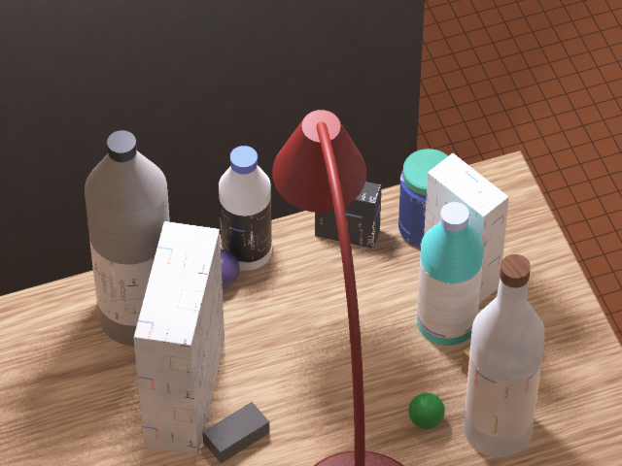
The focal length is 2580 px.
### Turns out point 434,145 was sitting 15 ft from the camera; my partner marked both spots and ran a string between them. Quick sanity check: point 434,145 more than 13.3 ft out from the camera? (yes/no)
Yes

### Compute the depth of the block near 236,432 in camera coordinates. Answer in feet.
10.7 ft

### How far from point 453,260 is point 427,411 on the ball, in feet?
0.6 ft

